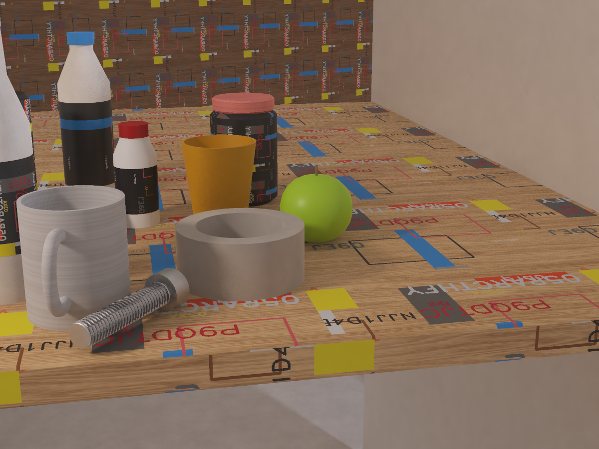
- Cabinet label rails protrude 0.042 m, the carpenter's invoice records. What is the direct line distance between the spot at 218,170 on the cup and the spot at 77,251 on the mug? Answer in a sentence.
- The vector from the spot at 218,170 on the cup to the spot at 77,251 on the mug has a length of 0.254 m.
